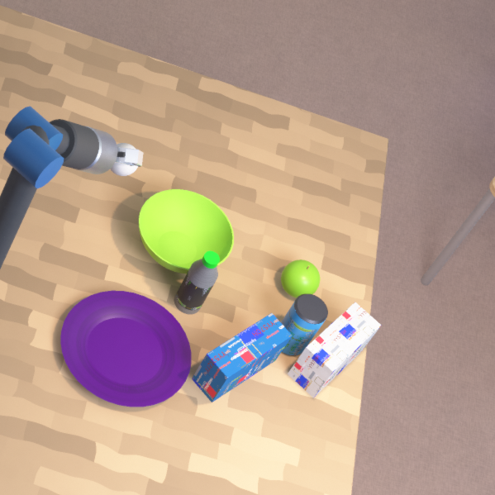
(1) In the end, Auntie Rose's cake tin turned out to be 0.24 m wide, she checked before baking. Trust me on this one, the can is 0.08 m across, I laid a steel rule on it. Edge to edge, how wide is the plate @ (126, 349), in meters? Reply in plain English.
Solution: The true width of the plate @ (126, 349) is 0.31 m.
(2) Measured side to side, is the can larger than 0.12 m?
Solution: no
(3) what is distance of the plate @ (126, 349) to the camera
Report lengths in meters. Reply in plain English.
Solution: The plate @ (126, 349) is at a depth of 3.24 m.
